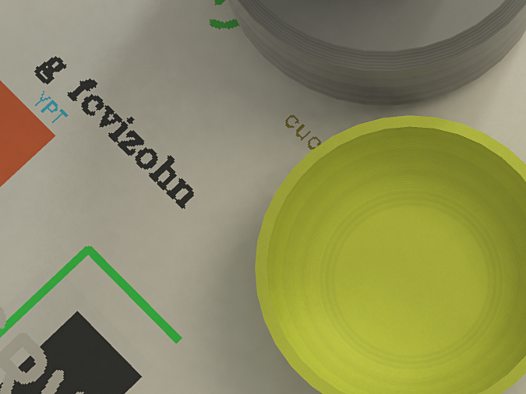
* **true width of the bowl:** 7.9 cm.
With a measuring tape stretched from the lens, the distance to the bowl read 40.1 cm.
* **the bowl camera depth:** 40.1 cm.
